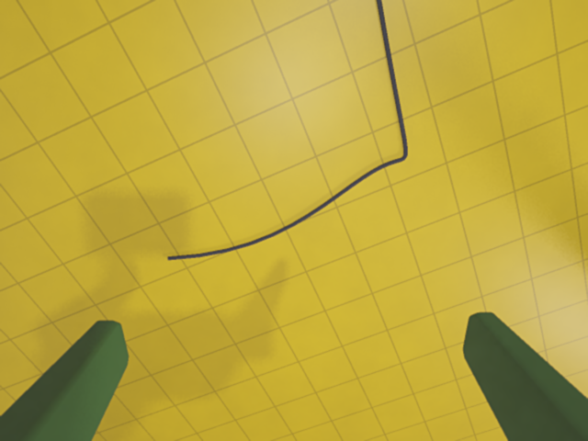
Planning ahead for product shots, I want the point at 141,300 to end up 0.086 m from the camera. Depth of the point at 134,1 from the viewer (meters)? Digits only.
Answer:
0.272
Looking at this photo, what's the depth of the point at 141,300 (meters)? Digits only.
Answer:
0.374
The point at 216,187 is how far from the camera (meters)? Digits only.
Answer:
0.33
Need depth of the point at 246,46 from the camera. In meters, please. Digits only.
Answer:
0.286
